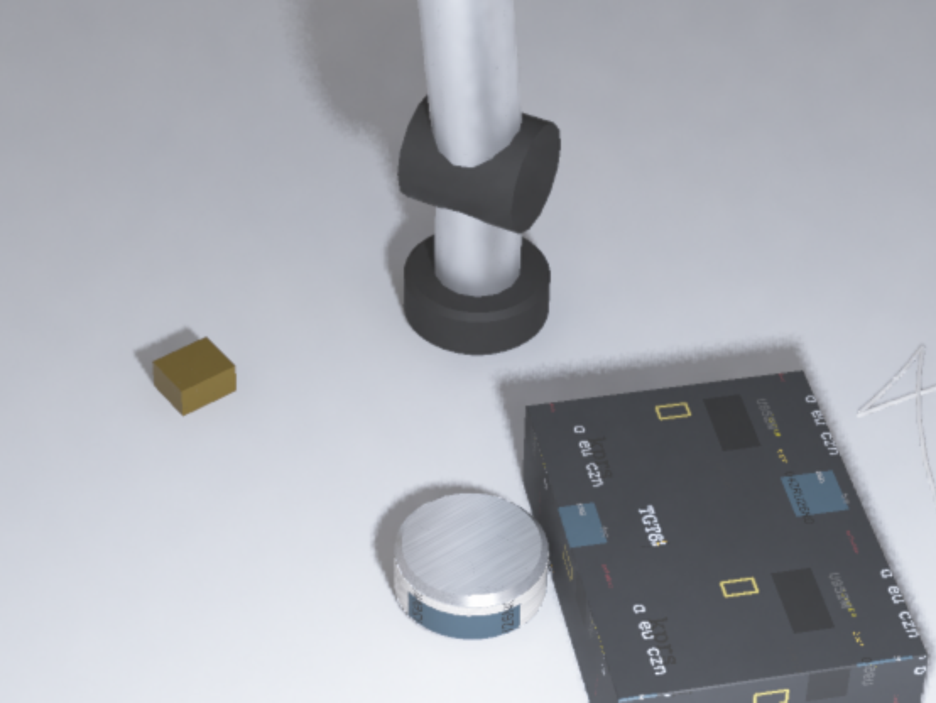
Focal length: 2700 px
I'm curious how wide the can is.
8 centimetres
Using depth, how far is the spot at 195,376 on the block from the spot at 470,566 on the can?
23 centimetres
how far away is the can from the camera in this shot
147 centimetres
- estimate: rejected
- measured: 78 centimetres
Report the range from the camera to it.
78 centimetres
